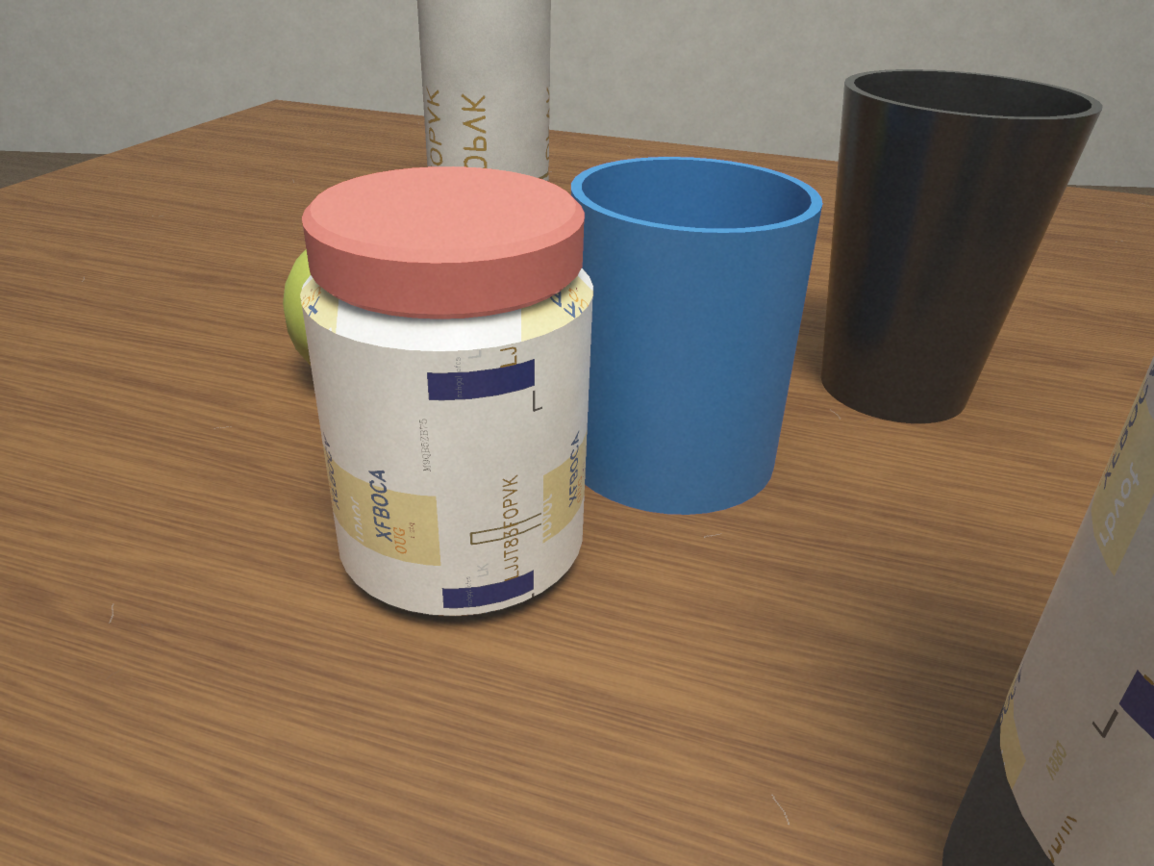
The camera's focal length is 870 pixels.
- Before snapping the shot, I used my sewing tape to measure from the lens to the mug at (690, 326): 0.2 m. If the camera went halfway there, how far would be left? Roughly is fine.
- 0.1 m
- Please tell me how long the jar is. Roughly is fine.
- 0.1 m
